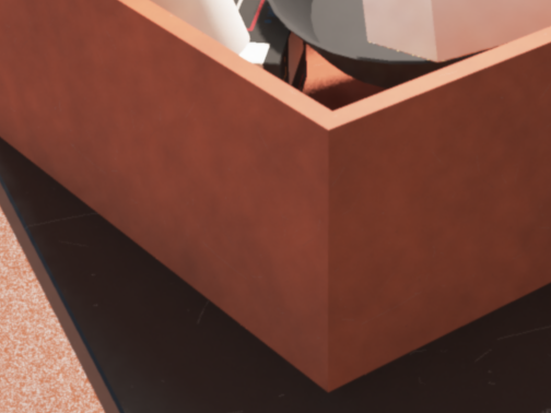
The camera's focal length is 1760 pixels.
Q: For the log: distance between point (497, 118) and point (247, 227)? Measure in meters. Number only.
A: 0.154
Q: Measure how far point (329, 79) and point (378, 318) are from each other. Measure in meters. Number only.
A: 0.348
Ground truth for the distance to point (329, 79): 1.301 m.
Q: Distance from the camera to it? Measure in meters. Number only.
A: 1.301
